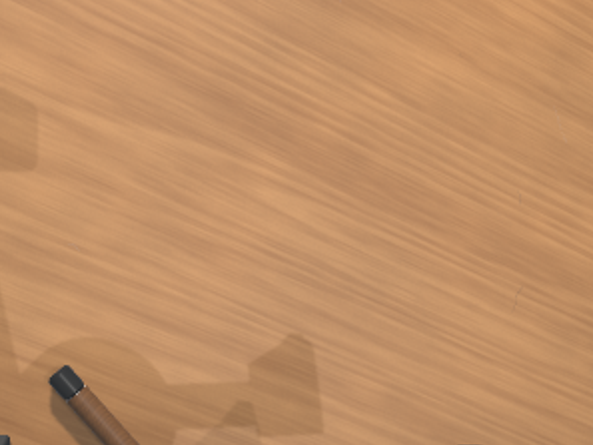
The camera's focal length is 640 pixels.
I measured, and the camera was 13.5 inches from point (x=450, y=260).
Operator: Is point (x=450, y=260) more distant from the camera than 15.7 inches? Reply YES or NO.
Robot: NO.
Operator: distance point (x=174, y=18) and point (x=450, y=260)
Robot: About 7.2 inches.
